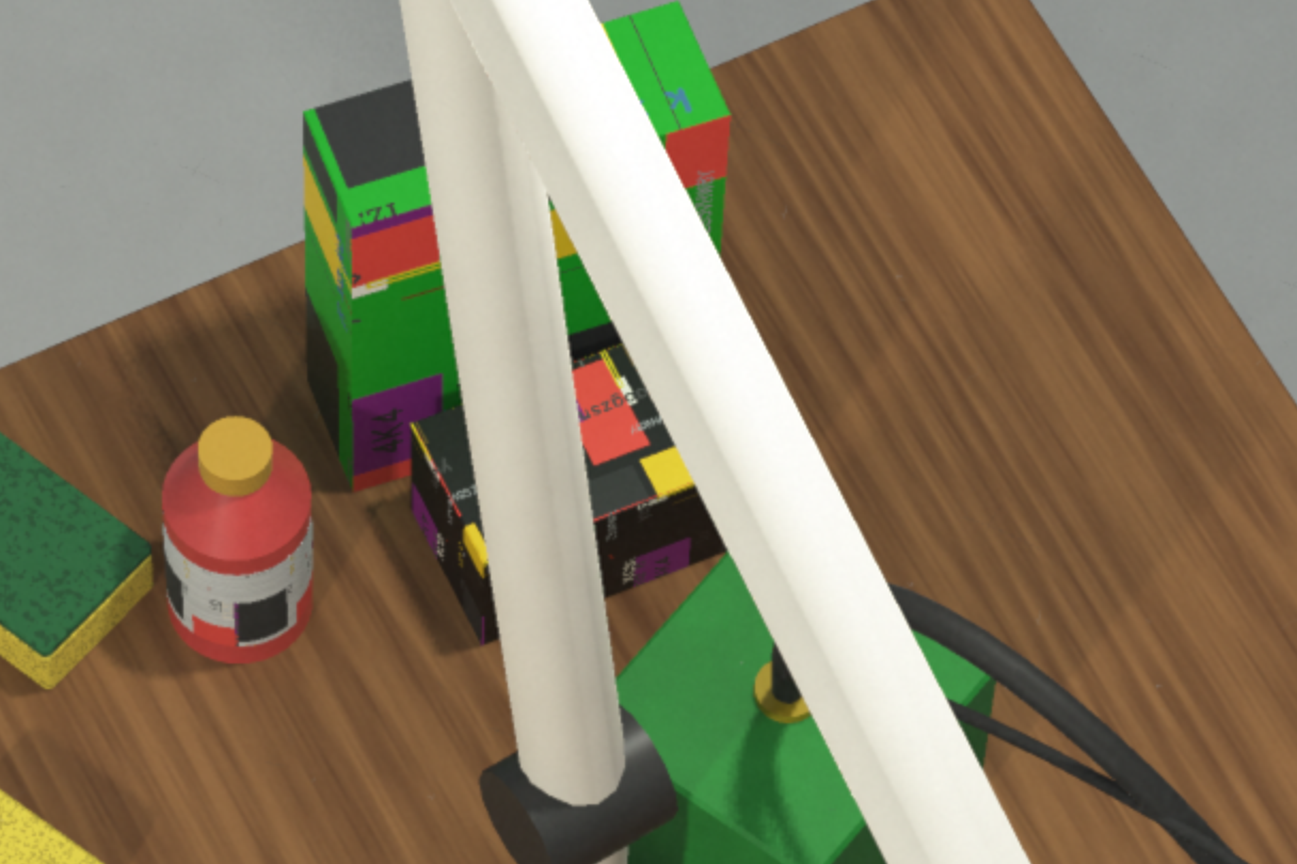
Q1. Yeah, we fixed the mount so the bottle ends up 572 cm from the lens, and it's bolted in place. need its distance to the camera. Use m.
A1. 5.72

